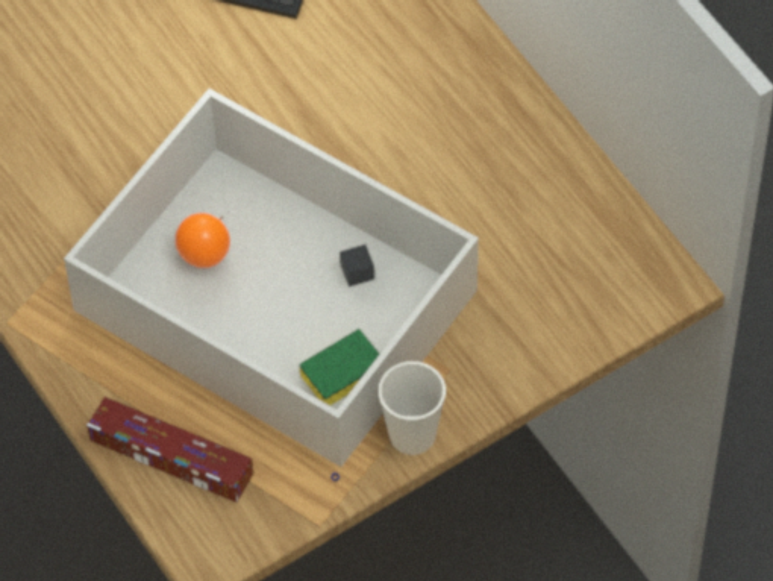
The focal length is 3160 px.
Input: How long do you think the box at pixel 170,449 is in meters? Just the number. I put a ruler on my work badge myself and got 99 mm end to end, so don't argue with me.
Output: 0.21
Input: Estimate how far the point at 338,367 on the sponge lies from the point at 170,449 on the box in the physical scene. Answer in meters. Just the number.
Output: 0.23
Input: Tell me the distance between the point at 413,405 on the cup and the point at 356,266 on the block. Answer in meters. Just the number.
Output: 0.2
